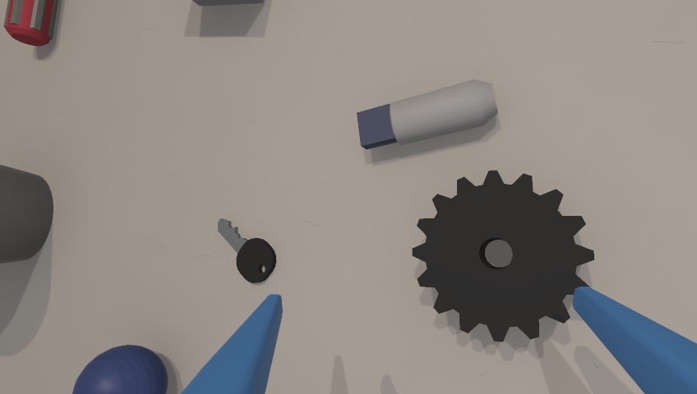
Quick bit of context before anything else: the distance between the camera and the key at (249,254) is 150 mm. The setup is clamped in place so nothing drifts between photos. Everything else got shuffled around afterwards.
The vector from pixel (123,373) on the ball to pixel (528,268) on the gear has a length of 137 mm.
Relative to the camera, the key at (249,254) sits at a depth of 150 mm.
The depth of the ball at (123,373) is 139 mm.
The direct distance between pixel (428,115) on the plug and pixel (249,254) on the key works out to 83 mm.
